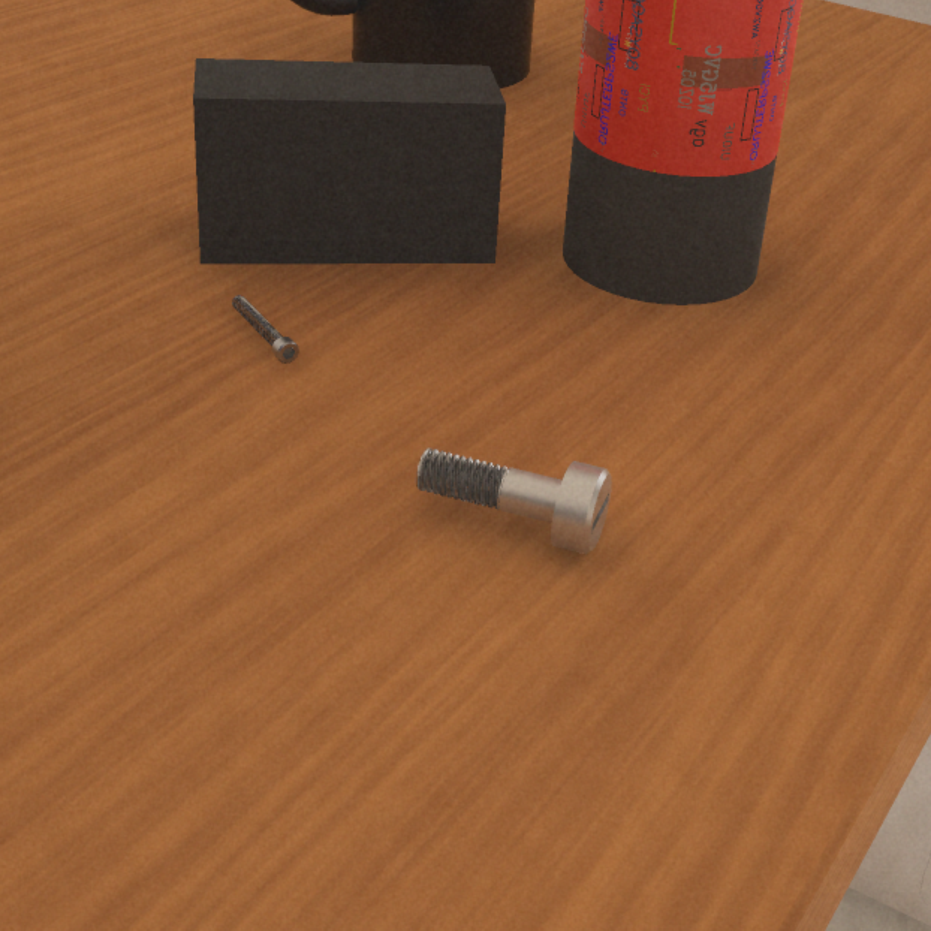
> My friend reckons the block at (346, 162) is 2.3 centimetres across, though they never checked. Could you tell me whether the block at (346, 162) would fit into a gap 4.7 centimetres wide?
nope
